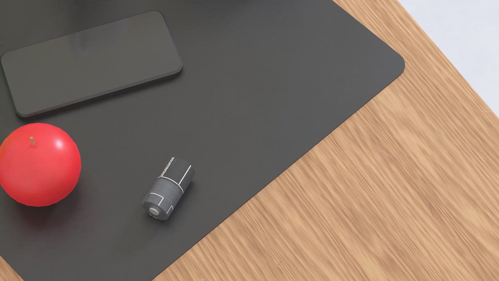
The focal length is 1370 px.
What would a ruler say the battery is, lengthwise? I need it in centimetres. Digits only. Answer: 5.5
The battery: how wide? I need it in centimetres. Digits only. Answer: 2.6
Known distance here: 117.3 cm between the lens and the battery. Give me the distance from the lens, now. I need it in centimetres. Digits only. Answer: 117.3
